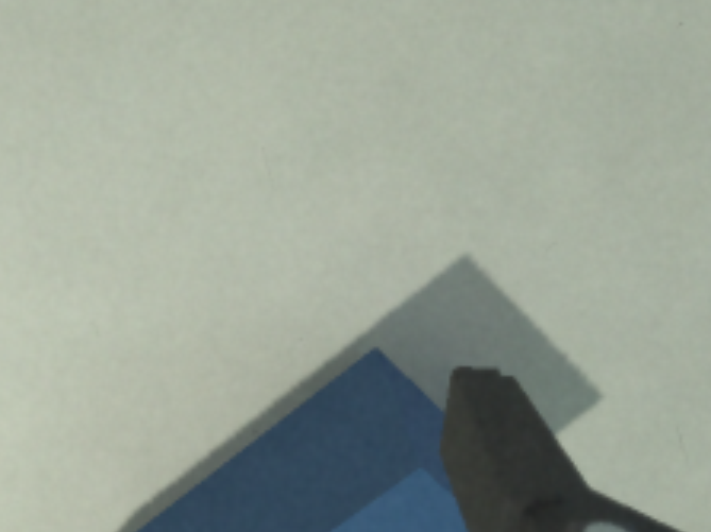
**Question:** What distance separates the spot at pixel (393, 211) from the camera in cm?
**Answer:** 21.1 centimetres.

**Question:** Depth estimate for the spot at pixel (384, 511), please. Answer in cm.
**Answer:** 19.5 centimetres.

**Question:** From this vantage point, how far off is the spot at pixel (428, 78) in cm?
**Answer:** 19.8 centimetres.

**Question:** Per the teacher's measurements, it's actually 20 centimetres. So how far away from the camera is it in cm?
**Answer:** 20 centimetres.

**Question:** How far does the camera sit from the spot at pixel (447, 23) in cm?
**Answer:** 19.5 centimetres.

